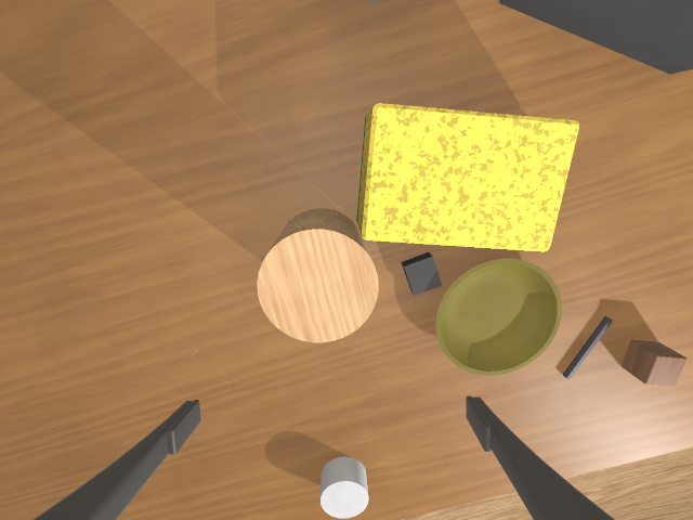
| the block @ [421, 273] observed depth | 22.3 cm |
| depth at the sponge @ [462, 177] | 17.7 cm |
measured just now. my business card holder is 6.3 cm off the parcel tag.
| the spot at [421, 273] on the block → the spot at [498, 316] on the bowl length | 6.5 cm |
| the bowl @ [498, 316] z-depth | 24 cm |
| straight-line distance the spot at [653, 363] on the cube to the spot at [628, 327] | 2.6 cm |
